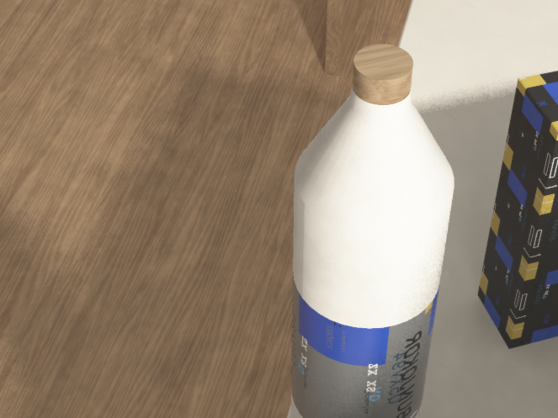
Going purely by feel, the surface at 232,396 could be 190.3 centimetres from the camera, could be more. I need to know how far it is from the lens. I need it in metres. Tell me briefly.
1.942 metres, roughly.

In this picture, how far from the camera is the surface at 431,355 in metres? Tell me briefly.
Maybe 0.831 metres.

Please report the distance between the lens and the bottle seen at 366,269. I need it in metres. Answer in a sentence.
The depth is 0.615 metres.

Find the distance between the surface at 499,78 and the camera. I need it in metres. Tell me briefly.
Somewhere near 1.065 metres.

